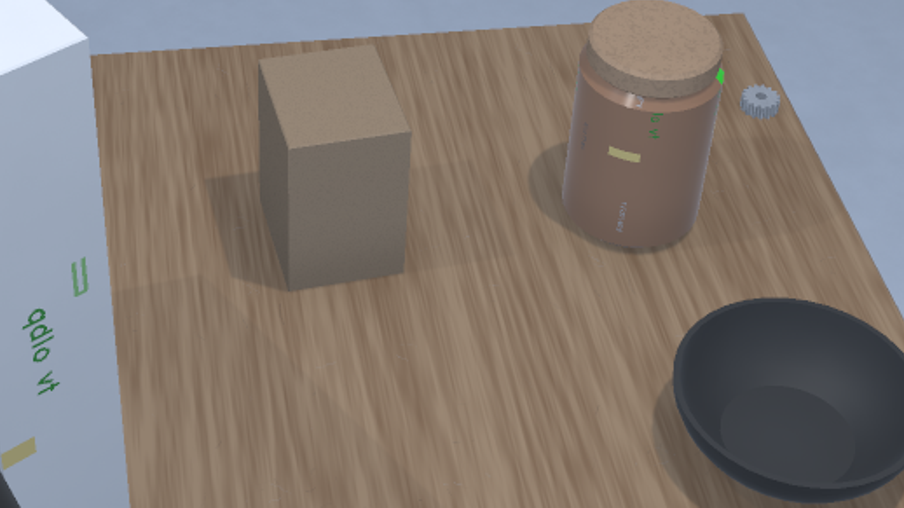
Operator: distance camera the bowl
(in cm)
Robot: 86.6
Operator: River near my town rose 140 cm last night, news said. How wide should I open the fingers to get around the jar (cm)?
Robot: 7.3
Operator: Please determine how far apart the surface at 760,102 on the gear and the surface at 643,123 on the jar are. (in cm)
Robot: 17.4
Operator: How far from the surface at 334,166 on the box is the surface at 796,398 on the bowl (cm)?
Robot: 25.3
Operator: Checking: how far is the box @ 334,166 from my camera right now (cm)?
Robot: 87.4
